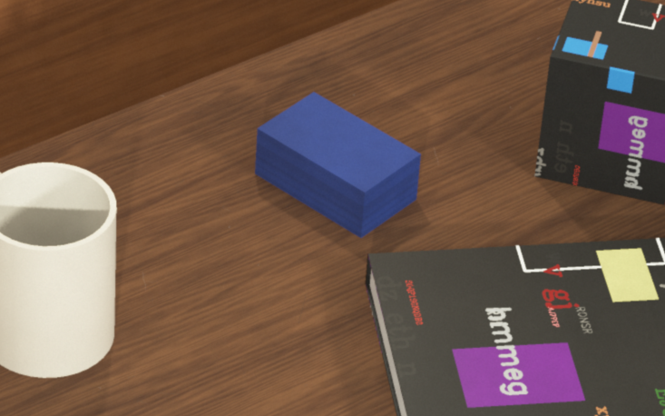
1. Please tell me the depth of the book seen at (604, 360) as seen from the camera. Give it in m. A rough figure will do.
1.5 m
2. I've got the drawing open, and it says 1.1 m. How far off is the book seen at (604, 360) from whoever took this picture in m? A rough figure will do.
1.1 m
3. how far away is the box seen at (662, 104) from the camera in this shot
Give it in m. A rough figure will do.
1.2 m
